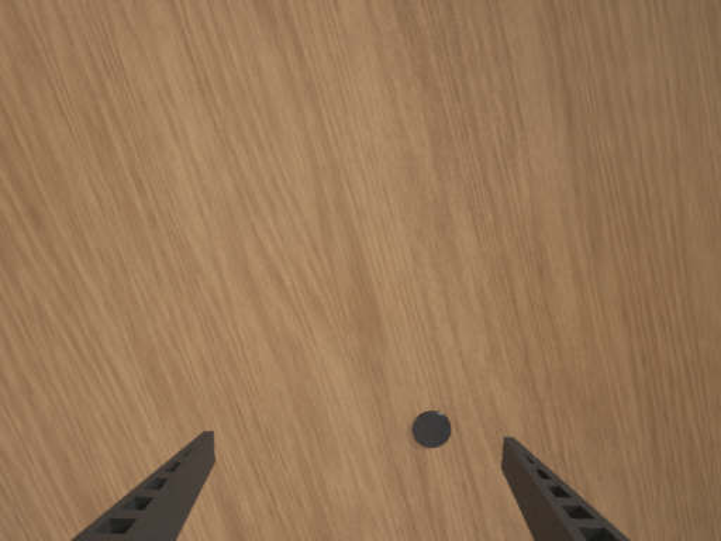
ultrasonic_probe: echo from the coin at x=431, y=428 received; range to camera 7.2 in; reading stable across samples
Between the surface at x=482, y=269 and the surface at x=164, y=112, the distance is 5.9 in.
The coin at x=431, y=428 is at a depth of 7.2 in.
